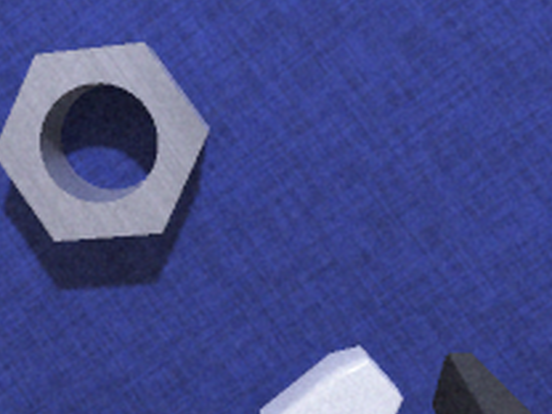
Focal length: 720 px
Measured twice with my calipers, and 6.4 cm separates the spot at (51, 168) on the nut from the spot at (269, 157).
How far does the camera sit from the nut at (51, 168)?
19 cm

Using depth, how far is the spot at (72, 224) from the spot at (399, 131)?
9.7 cm

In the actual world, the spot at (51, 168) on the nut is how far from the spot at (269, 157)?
6.4 cm

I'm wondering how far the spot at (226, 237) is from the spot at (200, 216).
1 cm

